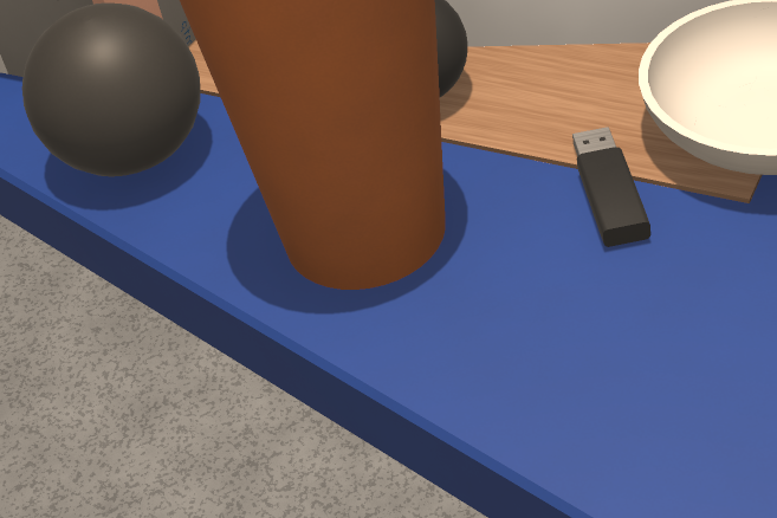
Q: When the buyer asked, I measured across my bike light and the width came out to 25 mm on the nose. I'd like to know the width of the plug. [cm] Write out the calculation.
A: Depth ≈ 43.5 cm
Endpoints: (587, 194), (632, 178)
Apparent size = √((632 - 587)² + (194 - 178)²) = 48 px
Focal length ≈ 1440 px
Physical size = depth × apparent size / focal length = 43.5 × 48 / 1440 = 1.4 cm
